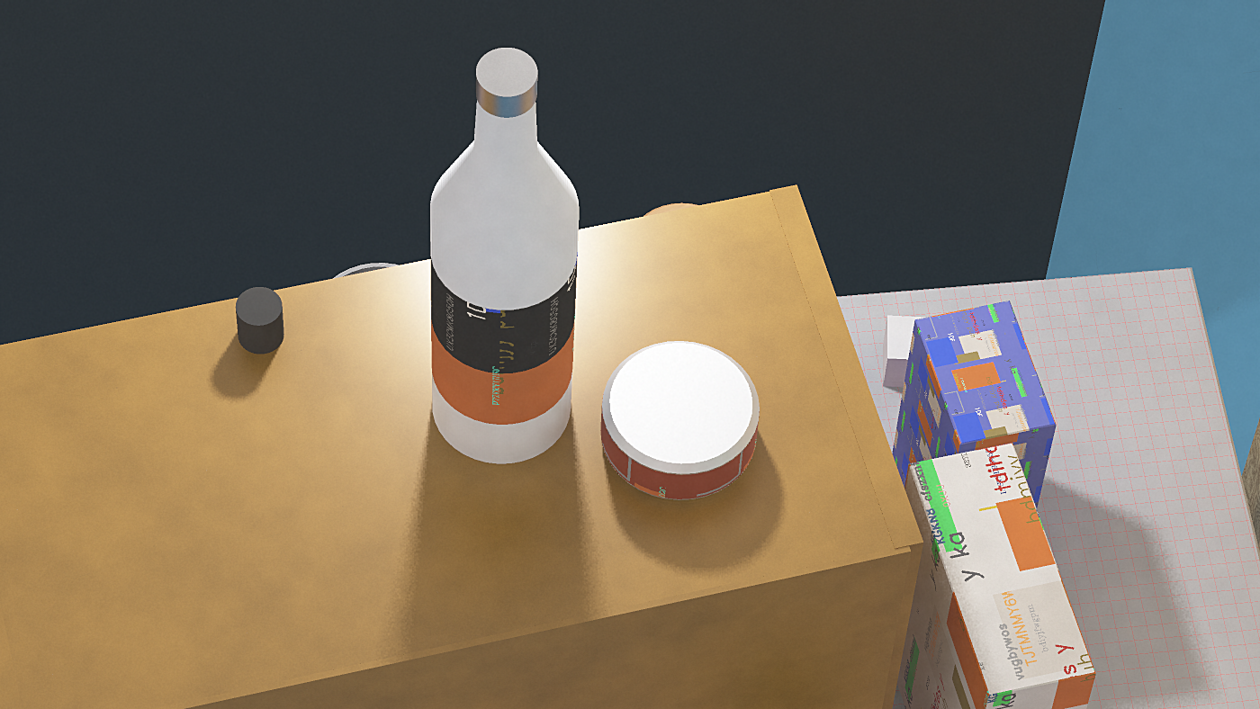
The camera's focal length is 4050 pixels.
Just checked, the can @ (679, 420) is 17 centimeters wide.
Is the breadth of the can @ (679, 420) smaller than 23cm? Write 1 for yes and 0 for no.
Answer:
1
